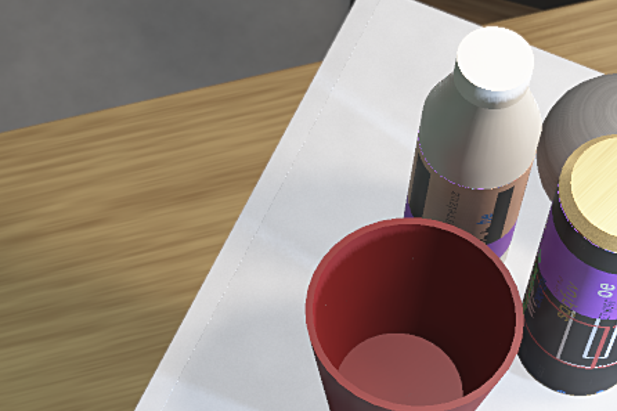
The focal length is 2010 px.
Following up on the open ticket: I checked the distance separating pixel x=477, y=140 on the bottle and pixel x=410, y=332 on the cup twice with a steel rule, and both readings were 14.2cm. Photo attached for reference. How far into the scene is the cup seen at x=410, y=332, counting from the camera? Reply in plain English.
Relative to the camera, the cup seen at x=410, y=332 sits at a depth of 108.8cm.
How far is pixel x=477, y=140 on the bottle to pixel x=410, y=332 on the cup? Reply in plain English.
A straight line from pixel x=477, y=140 on the bottle to pixel x=410, y=332 on the cup would be 14.2cm long.
